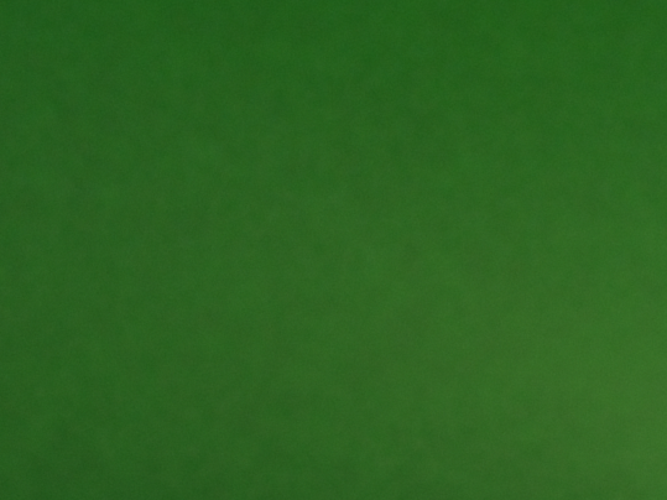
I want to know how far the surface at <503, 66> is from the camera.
Around 0.439 m
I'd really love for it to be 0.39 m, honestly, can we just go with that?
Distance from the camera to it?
Around 0.439 m
